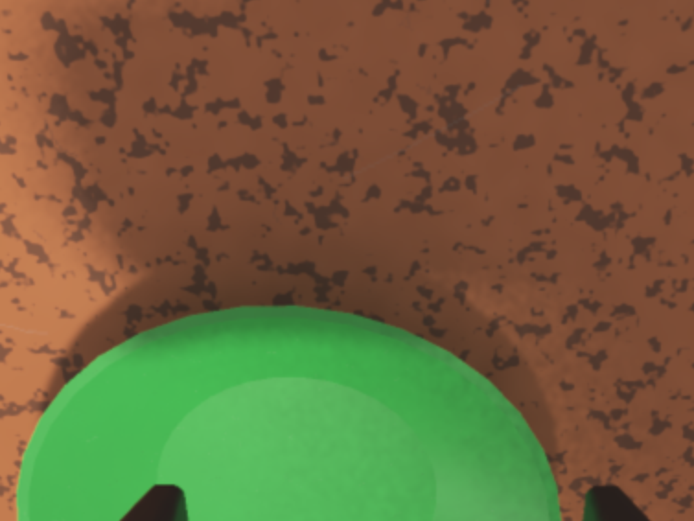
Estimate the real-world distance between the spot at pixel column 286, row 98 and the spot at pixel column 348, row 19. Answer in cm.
2.3 cm
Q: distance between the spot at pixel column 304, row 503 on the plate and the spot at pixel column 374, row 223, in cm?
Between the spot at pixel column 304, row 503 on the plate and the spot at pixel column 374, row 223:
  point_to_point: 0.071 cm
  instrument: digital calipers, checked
Roughly 8.8 cm. The 0.071 cm figure must have the wrong number or unit.
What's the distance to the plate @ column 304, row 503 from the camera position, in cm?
24.4 cm
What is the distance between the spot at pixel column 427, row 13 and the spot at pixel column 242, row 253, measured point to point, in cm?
7.4 cm
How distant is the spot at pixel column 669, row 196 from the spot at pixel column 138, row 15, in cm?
13.1 cm
